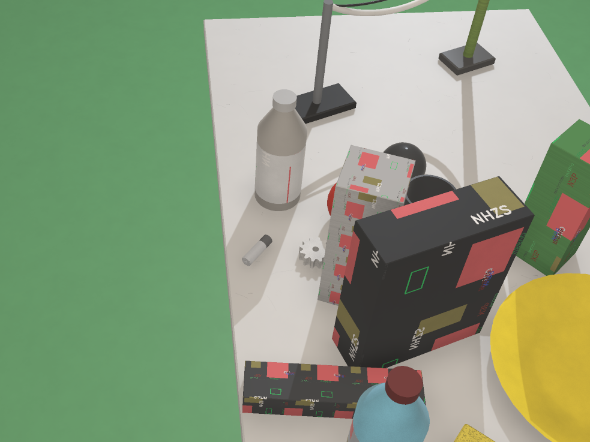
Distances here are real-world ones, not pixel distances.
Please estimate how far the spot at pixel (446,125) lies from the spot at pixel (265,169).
It comes to 353 millimetres.
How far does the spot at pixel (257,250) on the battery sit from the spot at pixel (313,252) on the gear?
approx 73 millimetres
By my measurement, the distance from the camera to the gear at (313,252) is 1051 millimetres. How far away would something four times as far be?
That comes to 4204 millimetres.
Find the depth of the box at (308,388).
879 millimetres.
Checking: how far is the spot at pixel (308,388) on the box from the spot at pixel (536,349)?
It comes to 319 millimetres.
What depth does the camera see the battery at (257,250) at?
That's 1048 millimetres.
